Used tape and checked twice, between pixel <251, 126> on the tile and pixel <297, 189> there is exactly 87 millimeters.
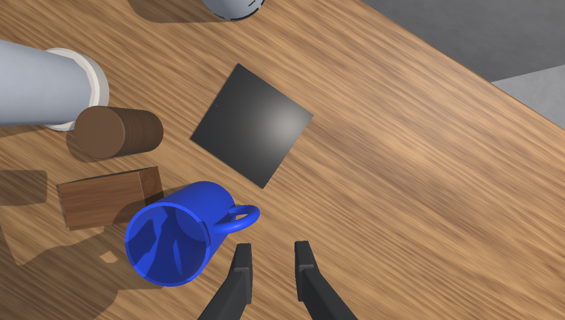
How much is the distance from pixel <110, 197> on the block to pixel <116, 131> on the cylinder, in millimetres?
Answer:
84 millimeters.
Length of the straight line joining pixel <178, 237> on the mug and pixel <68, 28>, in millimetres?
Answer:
266 millimeters.
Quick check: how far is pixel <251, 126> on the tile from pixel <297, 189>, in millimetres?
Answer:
87 millimeters.
